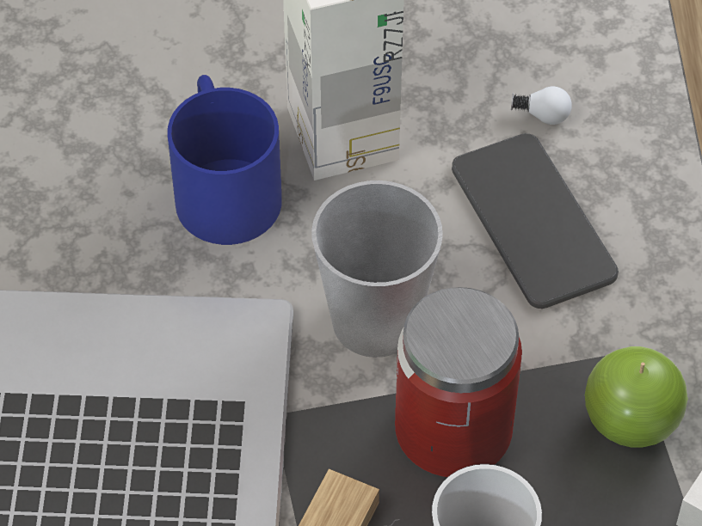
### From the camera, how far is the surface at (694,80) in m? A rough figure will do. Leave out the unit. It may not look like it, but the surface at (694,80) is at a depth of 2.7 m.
2.7

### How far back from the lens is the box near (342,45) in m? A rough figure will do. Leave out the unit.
1.5

